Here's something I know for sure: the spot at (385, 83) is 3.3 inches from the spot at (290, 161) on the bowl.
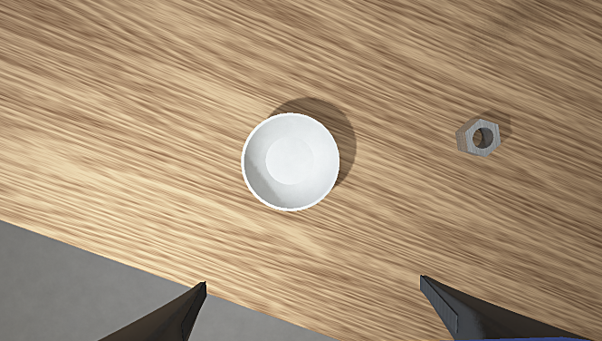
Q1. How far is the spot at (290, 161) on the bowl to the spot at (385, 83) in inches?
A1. 3.3 inches

